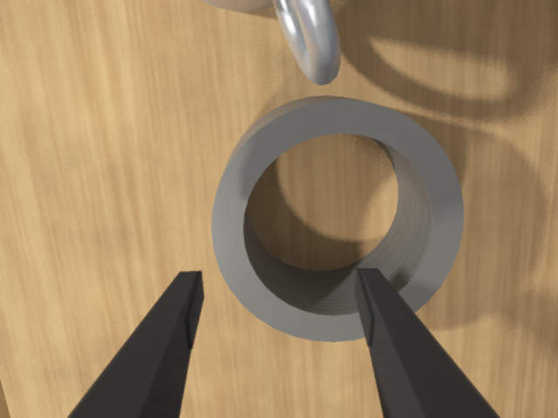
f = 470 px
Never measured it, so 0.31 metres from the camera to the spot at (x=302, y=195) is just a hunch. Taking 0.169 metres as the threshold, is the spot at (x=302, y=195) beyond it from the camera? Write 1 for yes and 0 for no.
1
